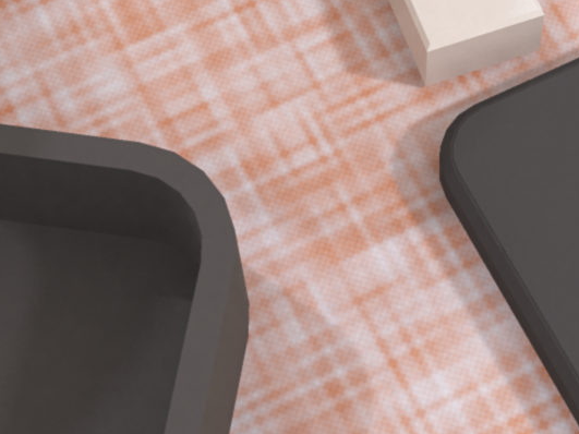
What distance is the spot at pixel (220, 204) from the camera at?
23.5 cm
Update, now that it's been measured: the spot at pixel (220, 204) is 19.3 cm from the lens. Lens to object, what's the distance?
19.3 cm
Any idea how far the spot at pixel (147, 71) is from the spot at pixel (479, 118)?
4.5 cm
